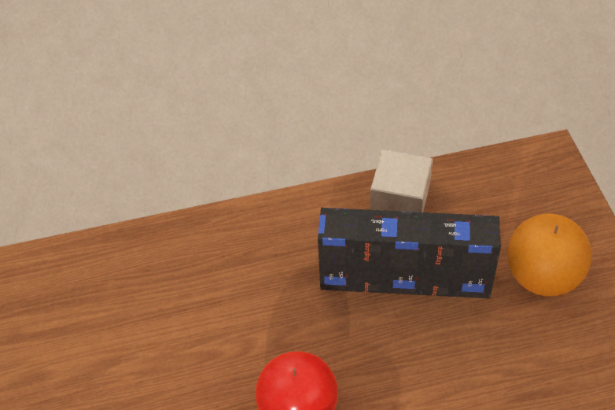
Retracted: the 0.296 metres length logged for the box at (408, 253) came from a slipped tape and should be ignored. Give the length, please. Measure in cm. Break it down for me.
Distance ≈ 87.1 cm
Opposite edges: (319, 248), (498, 257)
Size in the image = sqrt((498 - 319)^2 + (257 - 248)^2) = 179 px
Focal length ≈ 930 px
True size = distance * size in the image / focal length = 87.1 * 179 / 930 = 16.8 cm
